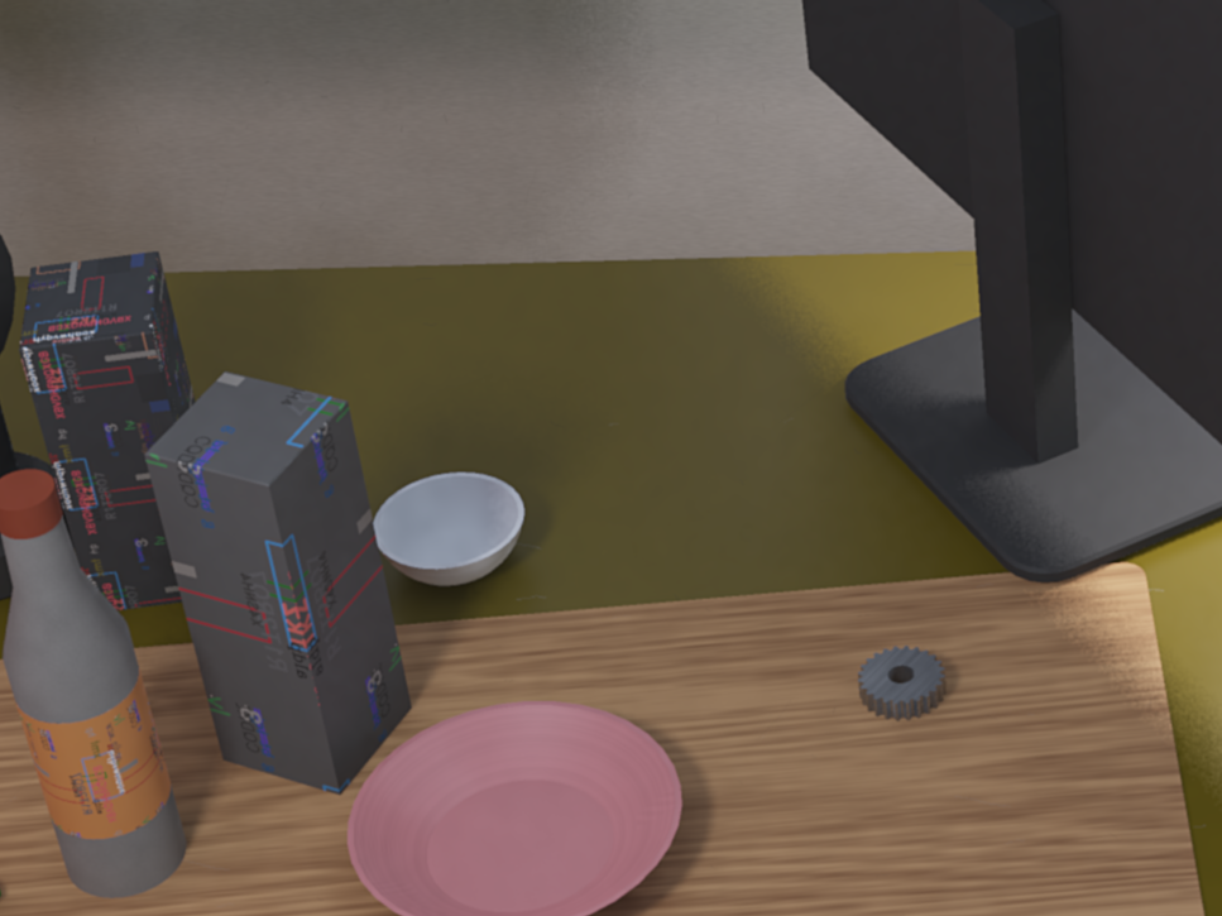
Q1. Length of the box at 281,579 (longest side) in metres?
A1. 0.22 meters

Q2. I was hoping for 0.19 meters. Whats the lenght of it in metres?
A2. 0.22 meters

